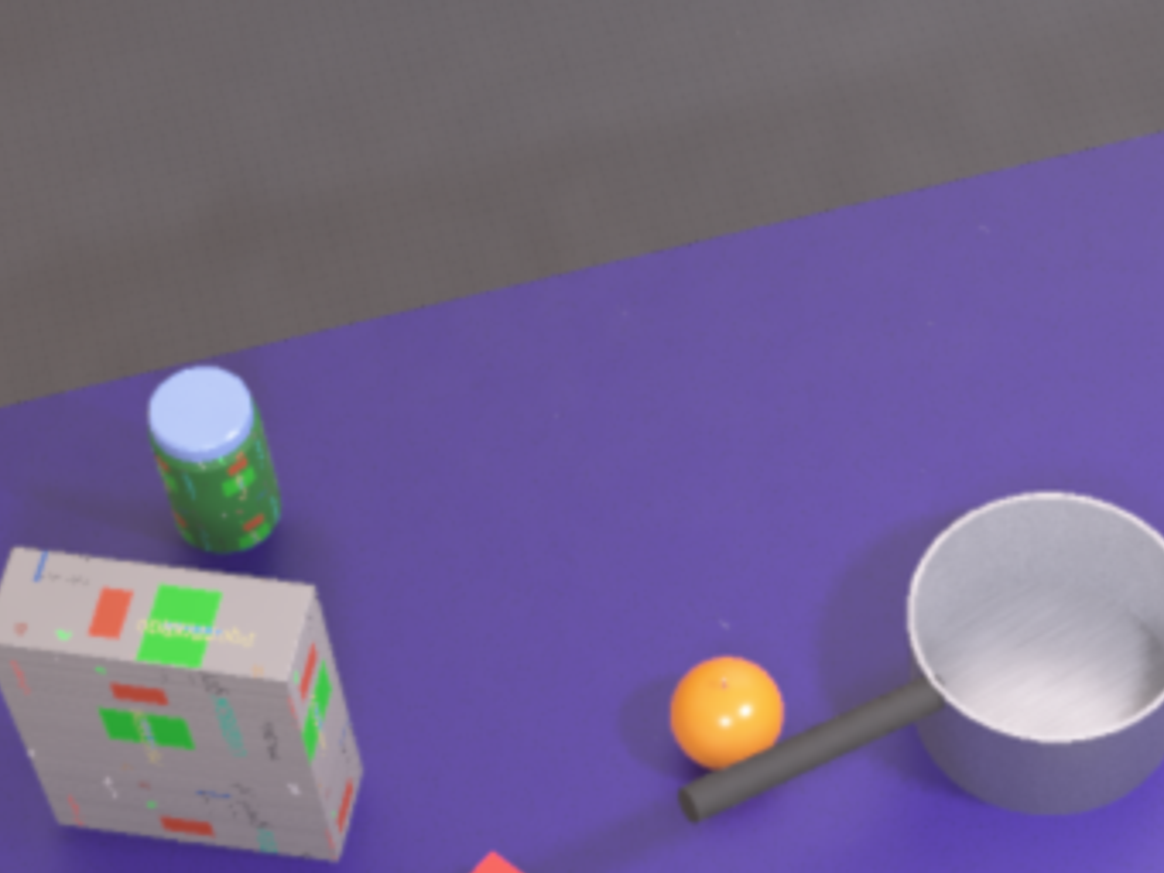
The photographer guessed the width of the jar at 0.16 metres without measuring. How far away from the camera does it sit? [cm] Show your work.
Actual span ≈ 6.3 cm
Edges: (163, 473), (265, 446)
Span in pixels = √((265 − 163)² + (473 − 446)²) = 106 px
Focal length ≈ 3350 px
Depth = focal length × actual span ÷ span in pixels = 3350 × 6.3 ÷ 106 = 199.1 cm
